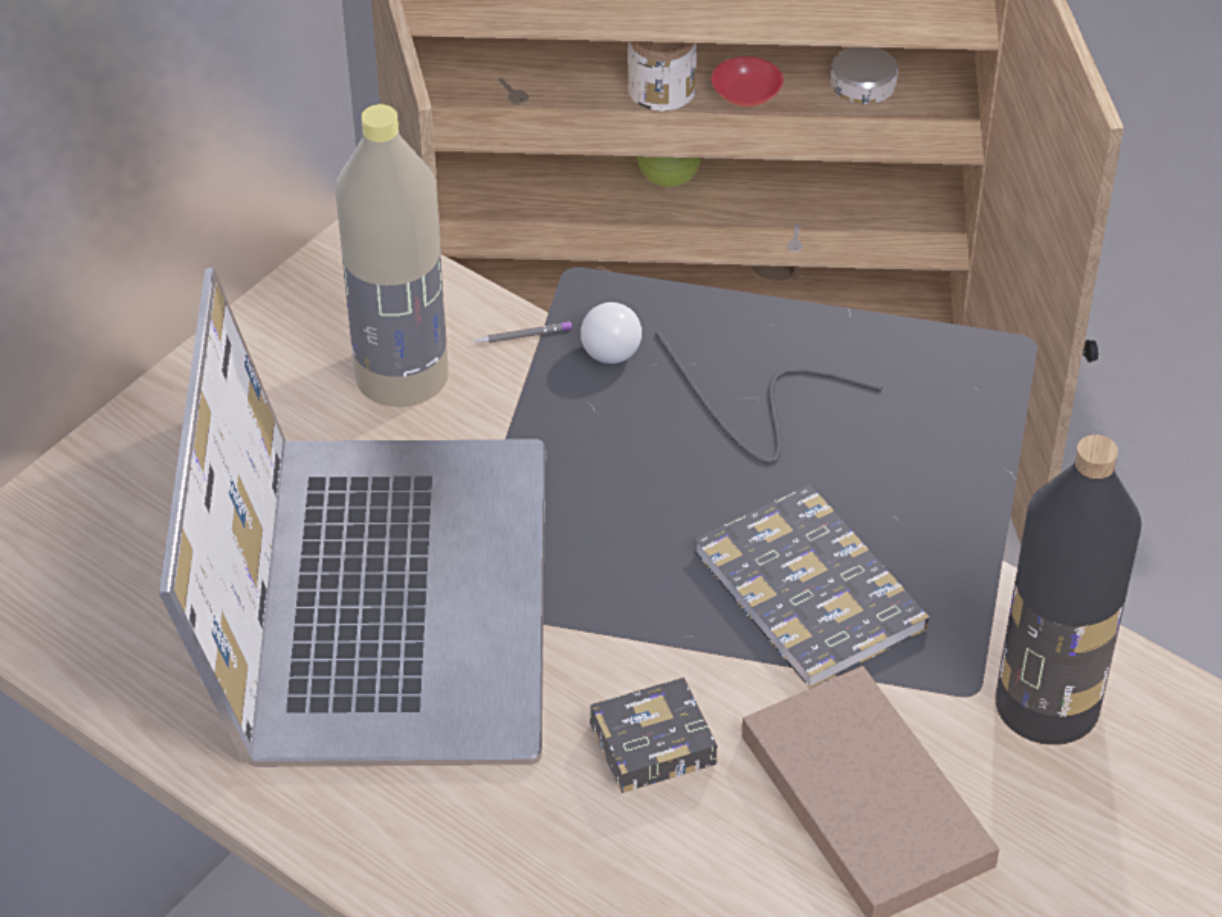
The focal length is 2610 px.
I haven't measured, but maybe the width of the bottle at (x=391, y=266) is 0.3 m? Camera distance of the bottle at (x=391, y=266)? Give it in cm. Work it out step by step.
Actual span ≈ 8.6 cm
Endpoints: (342, 259), (440, 252)
Apparent span = √((440 - 342)² + (259 - 252)²) = 98 px
Distance = focal length × actual span / apparent span = 2610 × 8.6 / 98 = 229.0 cm
